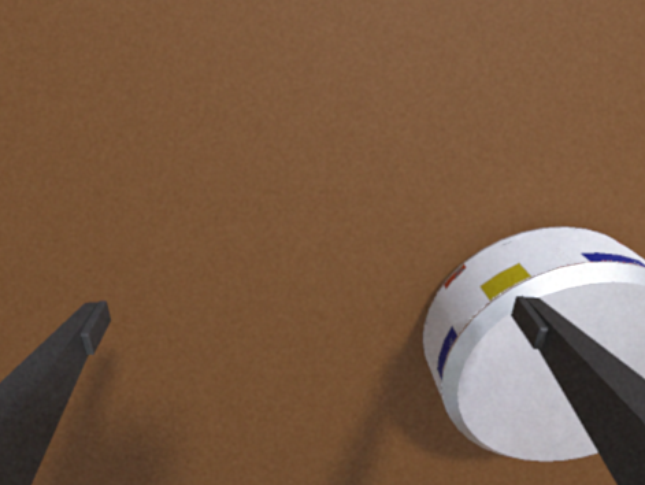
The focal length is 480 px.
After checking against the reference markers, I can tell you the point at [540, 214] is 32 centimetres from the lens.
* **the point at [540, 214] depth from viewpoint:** 32 centimetres
